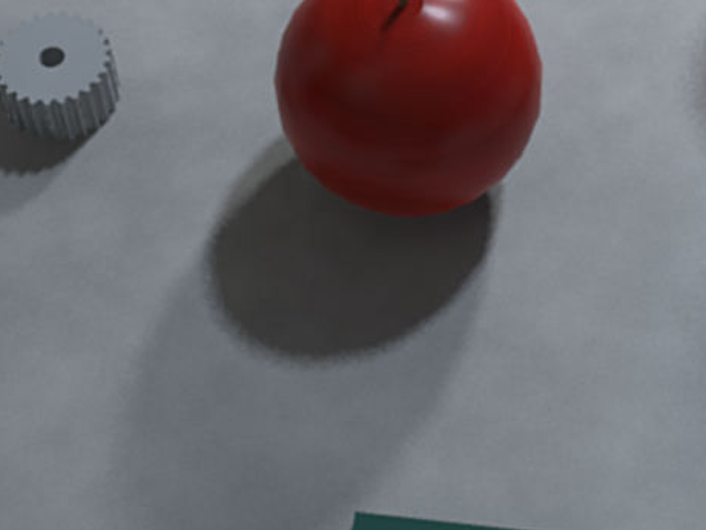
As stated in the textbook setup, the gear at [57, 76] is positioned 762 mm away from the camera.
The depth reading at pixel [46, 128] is 771 mm.
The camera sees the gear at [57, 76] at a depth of 762 mm.
